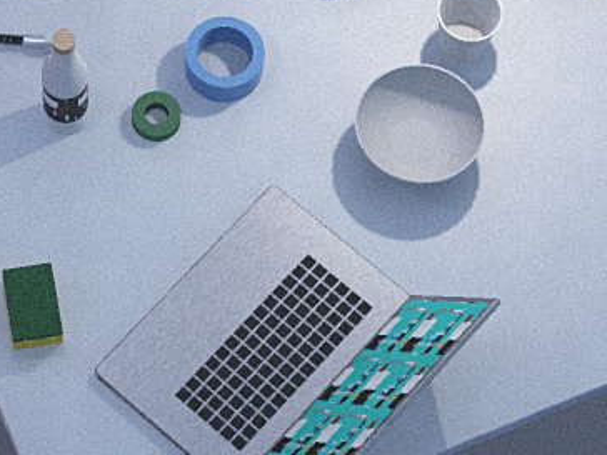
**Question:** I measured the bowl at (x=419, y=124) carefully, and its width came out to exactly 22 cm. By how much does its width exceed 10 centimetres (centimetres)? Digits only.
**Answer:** 12

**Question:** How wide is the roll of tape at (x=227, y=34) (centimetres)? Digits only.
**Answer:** 14

